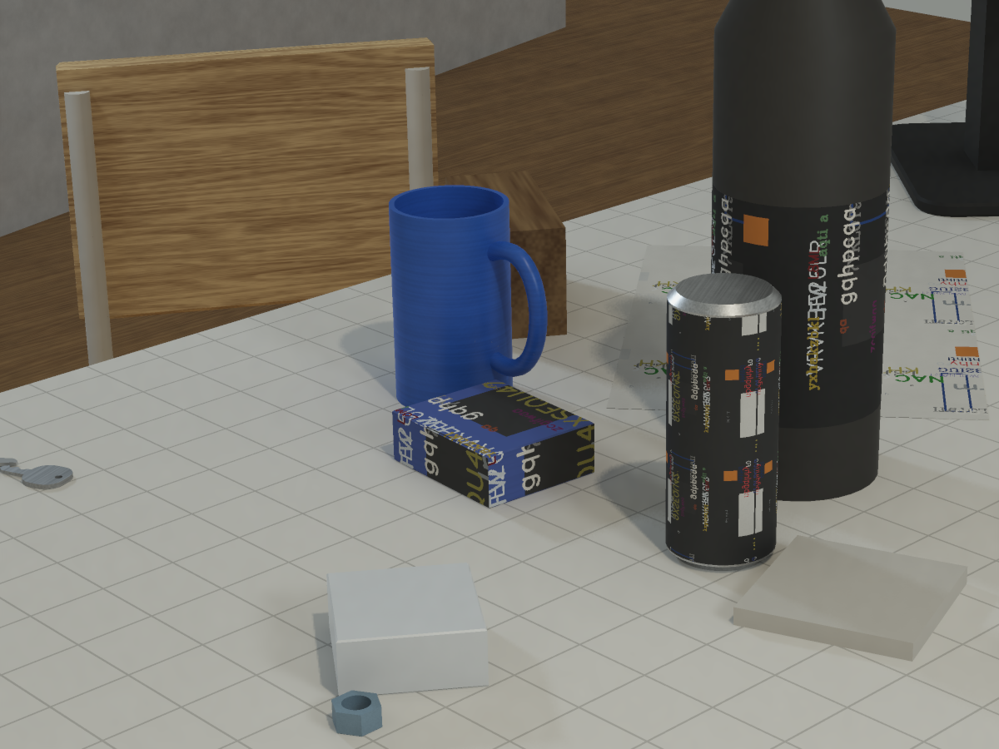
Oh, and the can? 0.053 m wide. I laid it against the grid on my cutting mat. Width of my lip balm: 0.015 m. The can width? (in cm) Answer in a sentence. The span of the can from edge to edge is 5.3 centimeters.
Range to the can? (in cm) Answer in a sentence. The depth at the can is 107.2 centimeters.
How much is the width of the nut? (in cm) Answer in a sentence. The physical width of the nut comes out to 2.1 centimeters.
